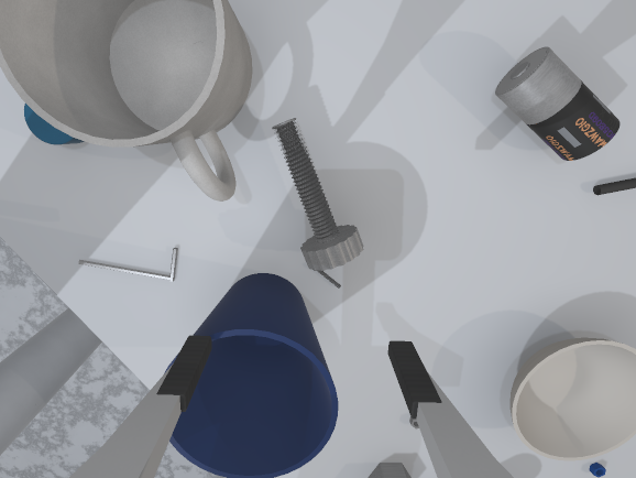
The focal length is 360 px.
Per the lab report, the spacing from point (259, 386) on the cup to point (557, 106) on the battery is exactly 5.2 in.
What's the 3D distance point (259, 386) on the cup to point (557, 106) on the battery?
That's given as 5.2 in.
